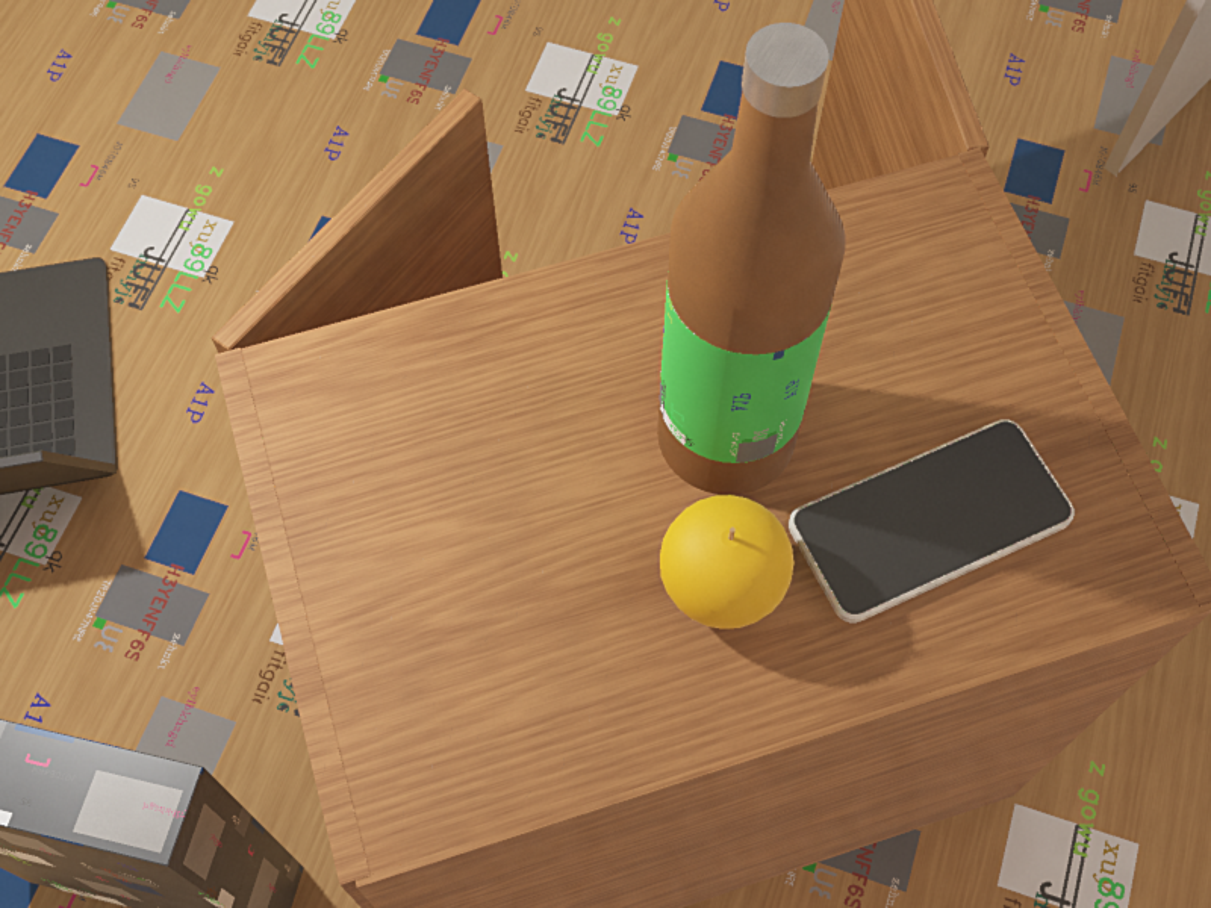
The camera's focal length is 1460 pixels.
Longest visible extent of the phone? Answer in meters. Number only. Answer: 0.141
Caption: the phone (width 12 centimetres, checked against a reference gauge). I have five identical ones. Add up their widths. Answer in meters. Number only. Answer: 0.6
